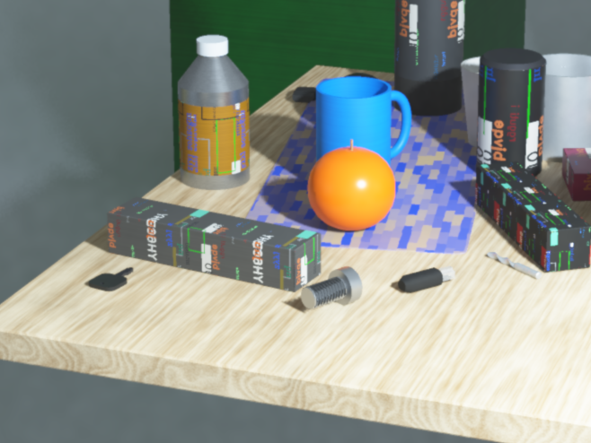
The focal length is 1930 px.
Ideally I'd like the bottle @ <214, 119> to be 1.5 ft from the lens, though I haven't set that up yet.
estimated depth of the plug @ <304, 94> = 7.1 ft
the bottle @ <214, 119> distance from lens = 6.2 ft
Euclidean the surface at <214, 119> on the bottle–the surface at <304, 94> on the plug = 1 ft
